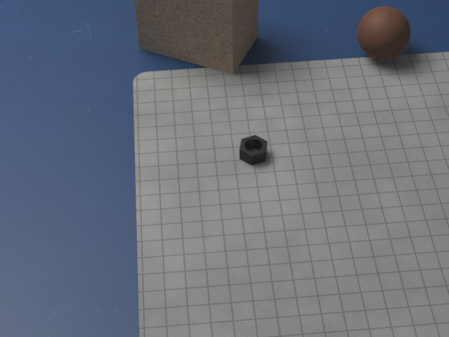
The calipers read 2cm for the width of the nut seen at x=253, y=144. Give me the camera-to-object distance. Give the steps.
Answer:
True size ≈ 2.0 cm (given)
Edge pixels: (239, 150), (266, 150)
Size in the image = 266 - 239 = 27 px
Focal length ≈ 920 px
Depth = focal length * true size / size in the image = 920 * 2.0 / 27 = 68.1 cm
